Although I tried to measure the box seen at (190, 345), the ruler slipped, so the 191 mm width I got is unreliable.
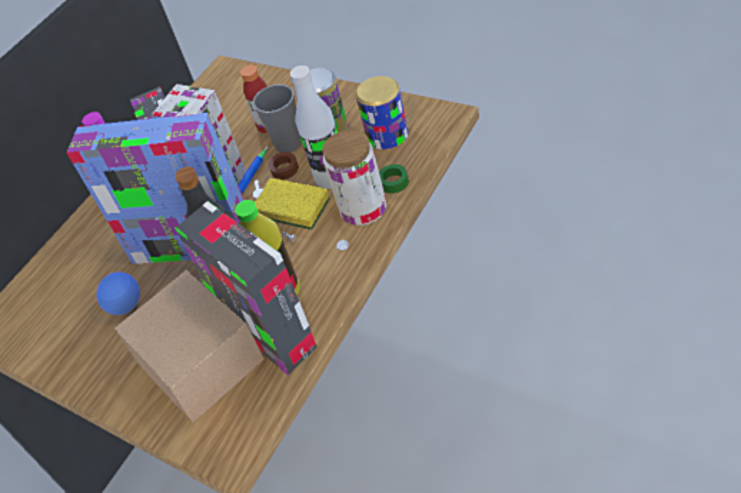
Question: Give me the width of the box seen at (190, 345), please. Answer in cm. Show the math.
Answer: Depth ≈ 120.0 cm
Edges: (151, 298), (231, 387)
Span in the image = √((231 − 151)² + (387 − 298)²) = 120 px
Focal length ≈ 850 px
Real span = depth × span in the image ÷ focal length = 120.0 × 120 ÷ 850 = 16.9 cm
